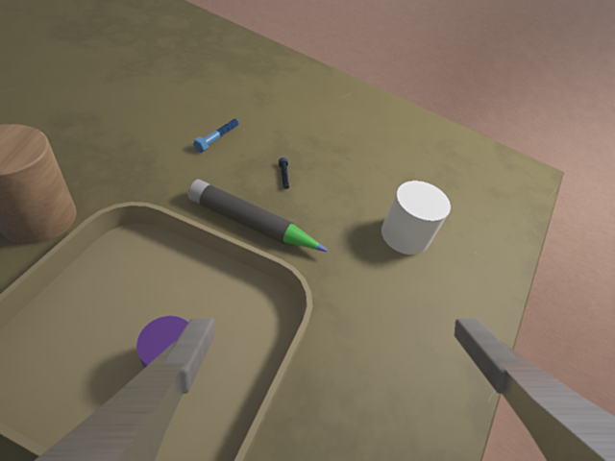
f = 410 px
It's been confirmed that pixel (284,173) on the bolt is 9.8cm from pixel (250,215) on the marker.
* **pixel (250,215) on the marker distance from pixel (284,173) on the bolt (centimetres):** 9.8
